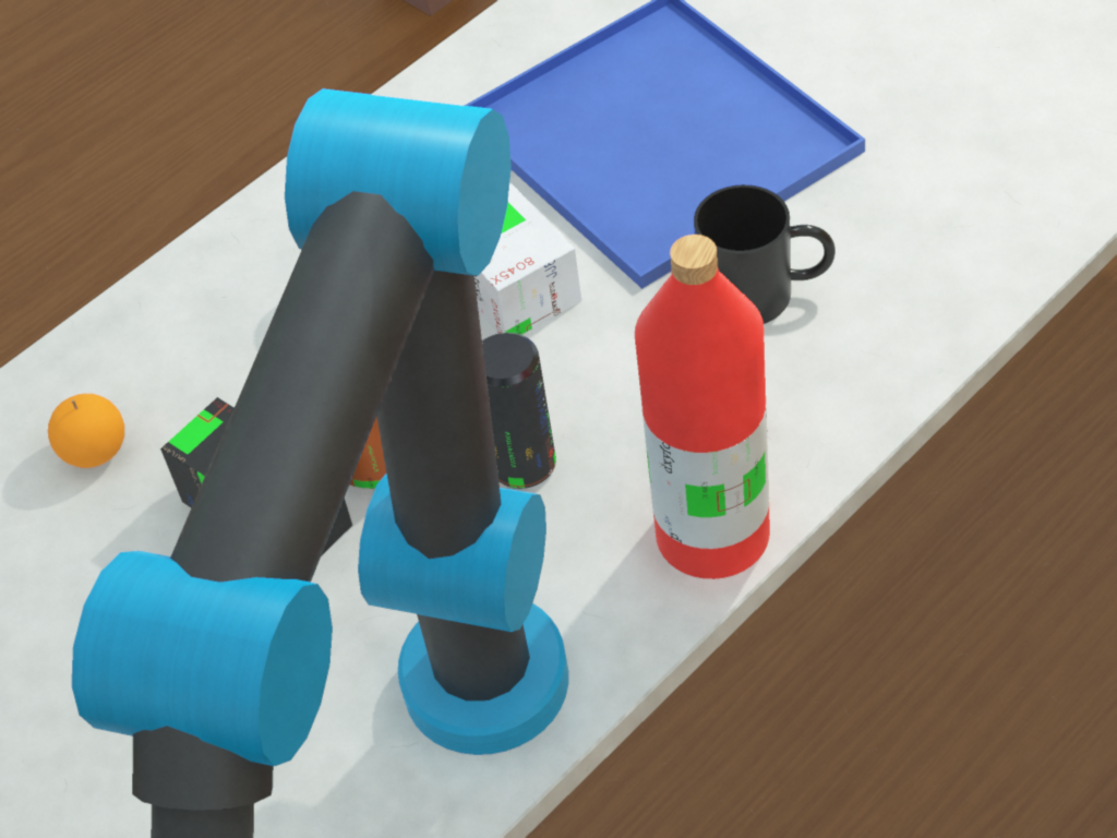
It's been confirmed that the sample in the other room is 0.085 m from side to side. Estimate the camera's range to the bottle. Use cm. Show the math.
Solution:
Real size ≈ 8.4 cm
Opposite edges: (643, 413), (764, 400)
Size in pixels = sqrt((764 - 643)^2 + (413 - 400)^2) = 122 px
Focal length ≈ 1990 px
Depth = focal length * real size / size in pixels = 1990 * 8.4 / 122 = 137.0 cm
